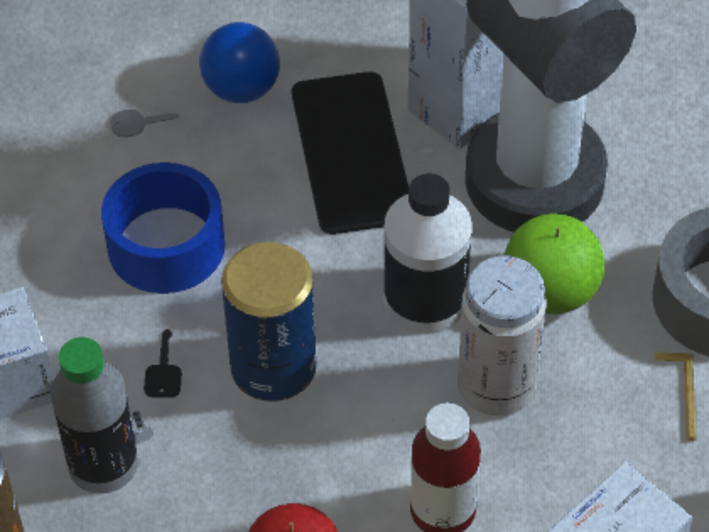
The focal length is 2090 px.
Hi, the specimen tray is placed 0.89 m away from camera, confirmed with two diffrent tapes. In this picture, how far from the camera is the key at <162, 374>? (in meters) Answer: 1.6
